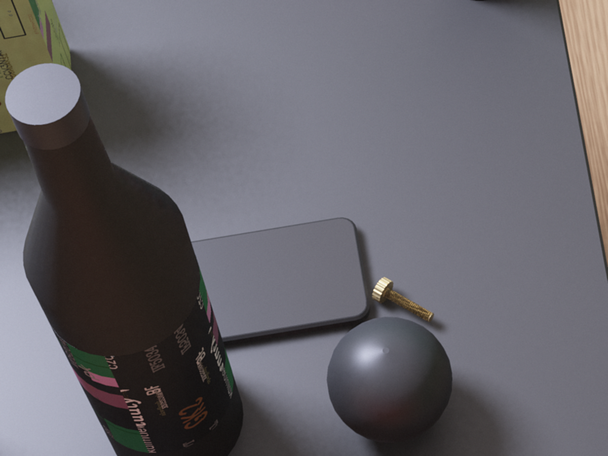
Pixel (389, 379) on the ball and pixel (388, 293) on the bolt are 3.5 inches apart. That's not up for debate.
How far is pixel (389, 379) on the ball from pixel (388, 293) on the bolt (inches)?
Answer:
3.5 inches.
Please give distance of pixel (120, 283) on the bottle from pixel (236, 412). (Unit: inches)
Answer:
About 6.6 inches.
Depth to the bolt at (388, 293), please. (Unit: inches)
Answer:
About 31.4 inches.
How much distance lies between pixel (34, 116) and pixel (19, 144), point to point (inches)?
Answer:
About 13.6 inches.
